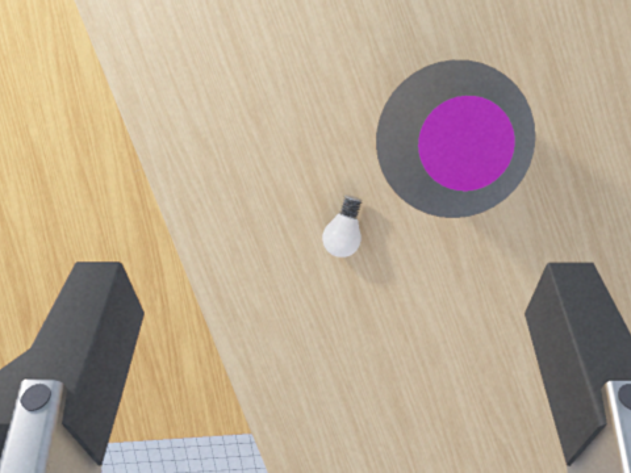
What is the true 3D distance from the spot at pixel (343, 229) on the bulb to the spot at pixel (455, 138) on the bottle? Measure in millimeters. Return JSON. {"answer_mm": 214}
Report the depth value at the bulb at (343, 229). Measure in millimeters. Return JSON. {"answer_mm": 386}
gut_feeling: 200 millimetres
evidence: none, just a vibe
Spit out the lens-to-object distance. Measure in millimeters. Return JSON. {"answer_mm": 386}
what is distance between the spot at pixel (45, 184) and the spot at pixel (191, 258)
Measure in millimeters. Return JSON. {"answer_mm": 131}
